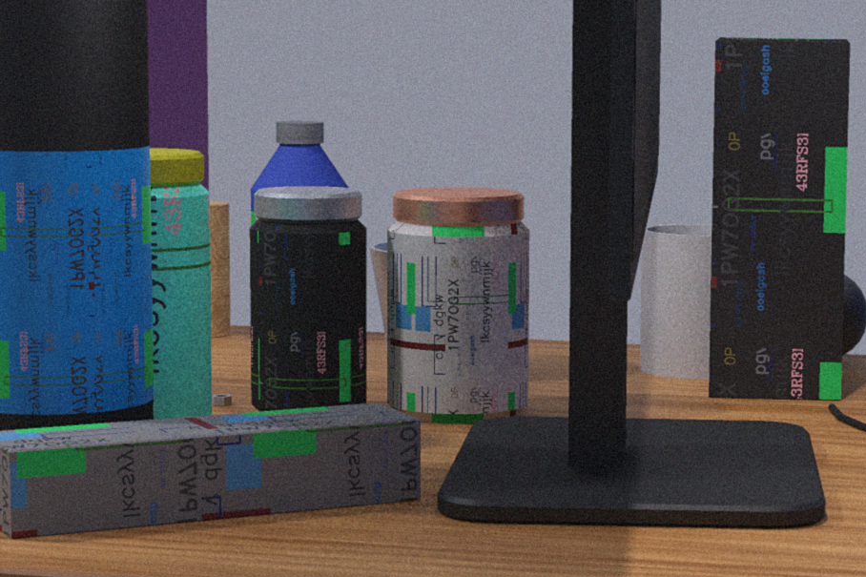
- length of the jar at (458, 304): 0.12 m
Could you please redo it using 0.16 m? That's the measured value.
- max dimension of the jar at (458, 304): 0.16 m
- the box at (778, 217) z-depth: 1.84 m
